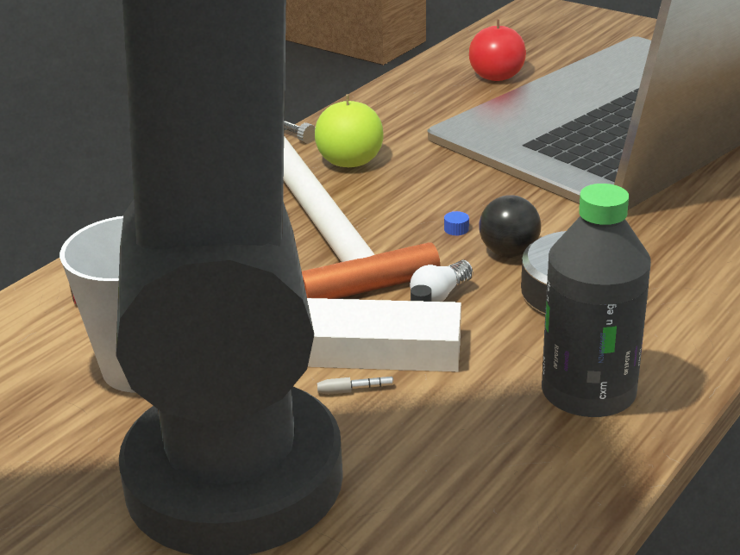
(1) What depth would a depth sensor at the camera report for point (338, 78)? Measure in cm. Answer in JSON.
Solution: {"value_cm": 298.3}
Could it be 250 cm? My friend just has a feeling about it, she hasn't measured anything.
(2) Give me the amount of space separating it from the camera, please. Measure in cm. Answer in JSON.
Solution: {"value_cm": 298.3}
